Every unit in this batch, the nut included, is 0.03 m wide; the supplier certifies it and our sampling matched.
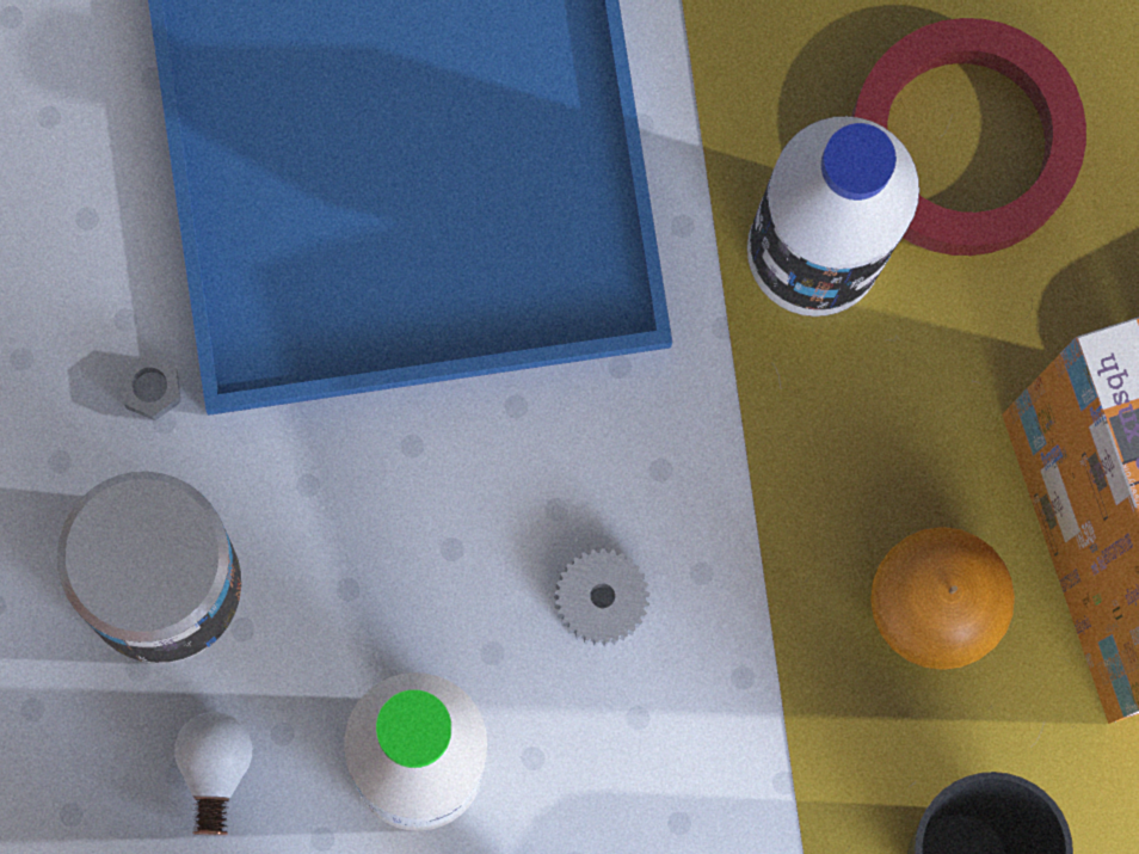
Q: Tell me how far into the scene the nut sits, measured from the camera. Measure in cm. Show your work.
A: True size = 3.0 cm (as stated)
Opposite edges: (122, 390), (178, 383)
Size in pixels = √((178 - 122)² + (390 - 383)²) = 56 px
Focal length ≈ 3690 px
Distance = focal length · true size / size in pixels = 3690 · 3.0 / 56 = 197.7 cm
